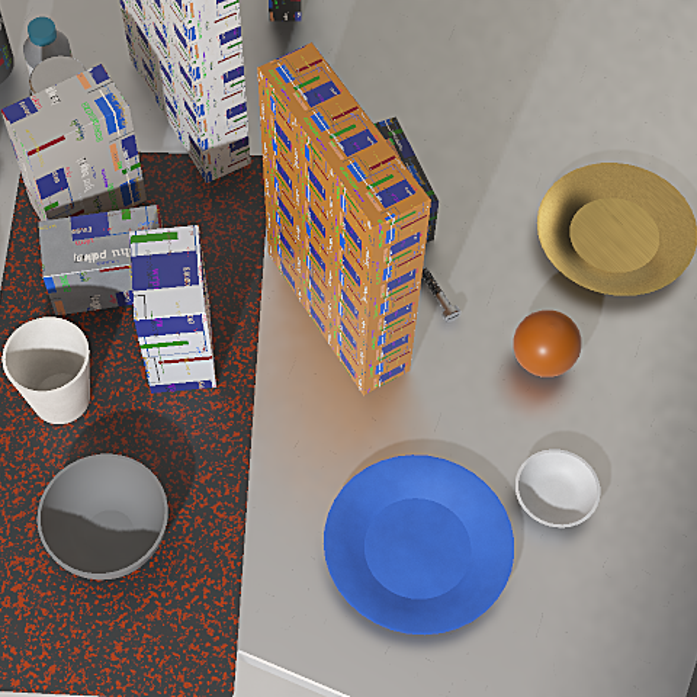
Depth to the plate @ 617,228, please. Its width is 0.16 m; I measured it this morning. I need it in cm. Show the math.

True size = 16.0 cm, as given
Opposite edges: (537, 229), (696, 229)
Apparent size = 696 − 537 = 159 px
Focal length ≈ 1410 px
Distance from the camera = focal length × true size / apparent size = 1410 × 16.0 / 159 = 141.9 cm
